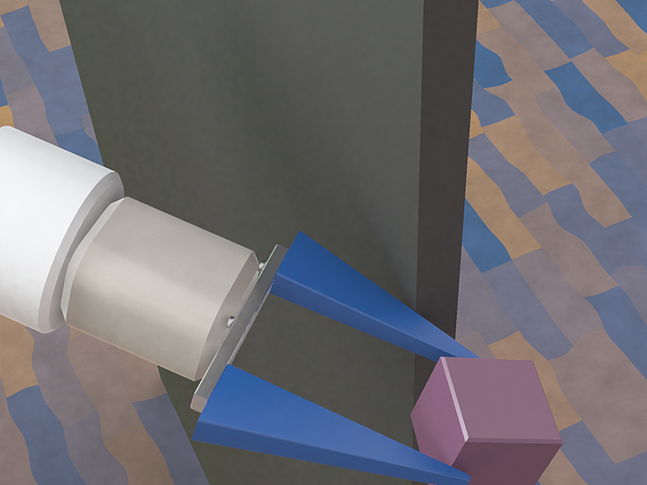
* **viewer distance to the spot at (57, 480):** 67 in.
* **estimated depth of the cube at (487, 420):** 17 in.
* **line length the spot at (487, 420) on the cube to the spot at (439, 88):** 5 in.
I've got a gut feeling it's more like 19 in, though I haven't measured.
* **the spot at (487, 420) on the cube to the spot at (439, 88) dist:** 5 in.
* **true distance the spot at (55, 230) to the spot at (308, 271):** 4 in.
